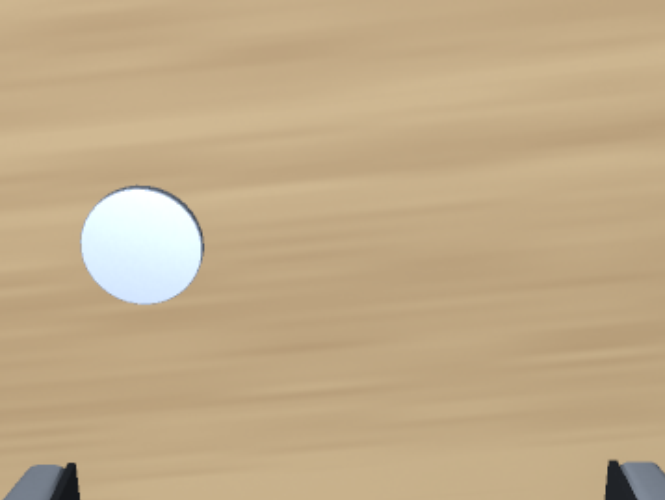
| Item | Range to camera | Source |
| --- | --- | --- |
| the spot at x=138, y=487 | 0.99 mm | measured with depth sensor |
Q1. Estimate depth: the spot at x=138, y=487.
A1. I think there's been a mix-up: it looks like 154 mm, not 0.99 mm.

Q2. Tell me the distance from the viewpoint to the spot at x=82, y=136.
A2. 135 mm

